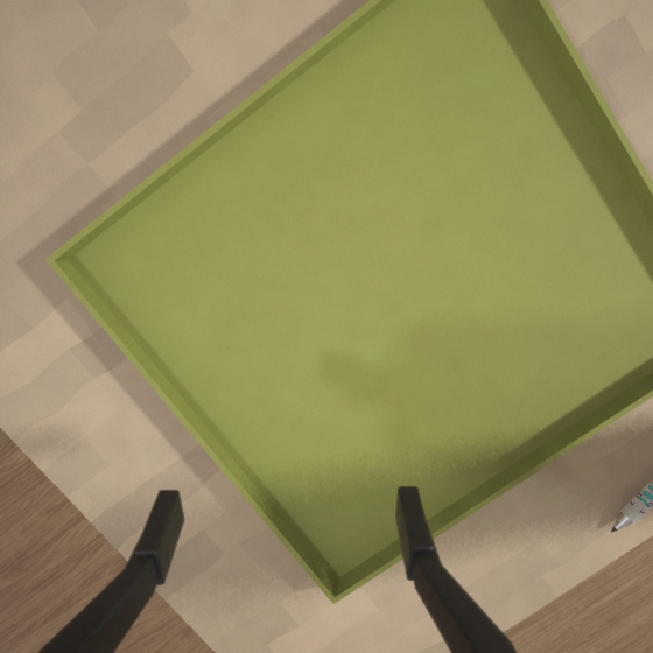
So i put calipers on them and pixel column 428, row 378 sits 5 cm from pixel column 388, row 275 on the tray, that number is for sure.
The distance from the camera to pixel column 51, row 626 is 87 cm.
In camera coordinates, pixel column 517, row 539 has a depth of 22 cm.
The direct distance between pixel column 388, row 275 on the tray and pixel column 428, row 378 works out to 5 cm.
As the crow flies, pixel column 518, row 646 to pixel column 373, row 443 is 95 cm.
